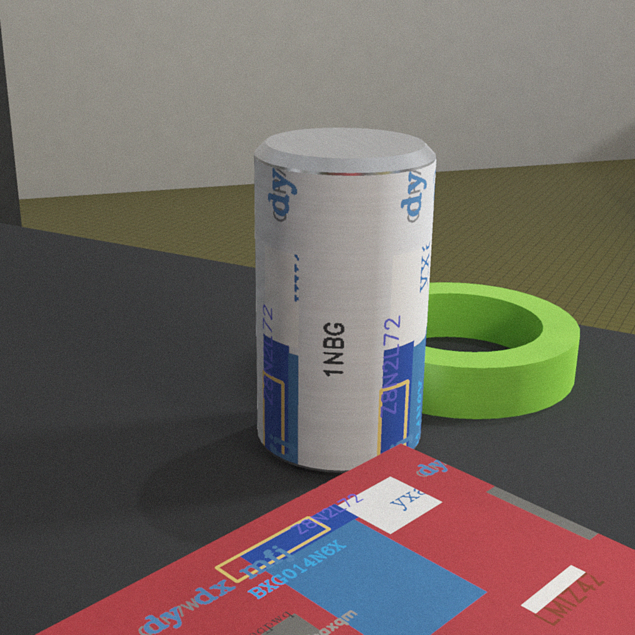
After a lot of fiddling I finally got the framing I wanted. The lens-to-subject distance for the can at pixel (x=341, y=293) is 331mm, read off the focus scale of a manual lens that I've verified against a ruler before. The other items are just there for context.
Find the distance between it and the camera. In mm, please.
331mm

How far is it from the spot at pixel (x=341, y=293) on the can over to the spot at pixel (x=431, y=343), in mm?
164mm

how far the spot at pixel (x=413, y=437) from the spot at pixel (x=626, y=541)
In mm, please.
87mm

